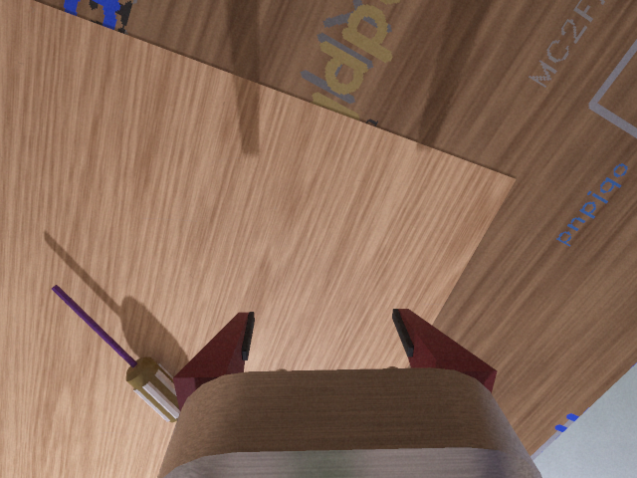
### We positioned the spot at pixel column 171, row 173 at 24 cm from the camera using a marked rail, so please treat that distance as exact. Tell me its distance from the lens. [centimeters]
24 cm

